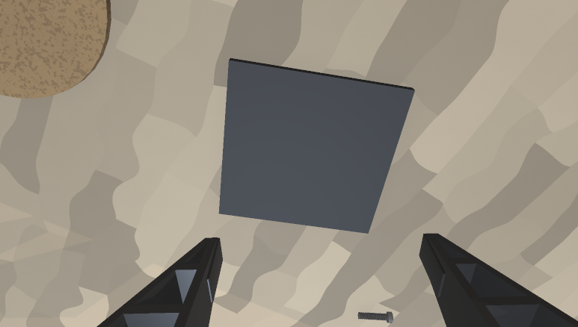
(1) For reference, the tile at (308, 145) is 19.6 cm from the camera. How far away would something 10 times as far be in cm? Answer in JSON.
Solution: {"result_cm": 196}
